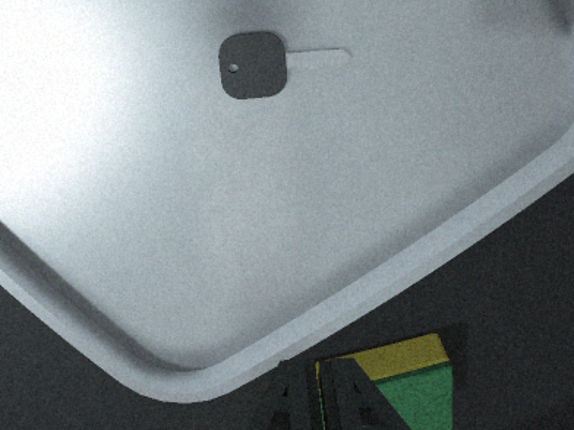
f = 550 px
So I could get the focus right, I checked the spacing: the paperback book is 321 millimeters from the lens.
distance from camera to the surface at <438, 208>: 263 millimeters.
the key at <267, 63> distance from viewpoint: 217 millimeters.
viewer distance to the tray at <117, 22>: 204 millimeters.
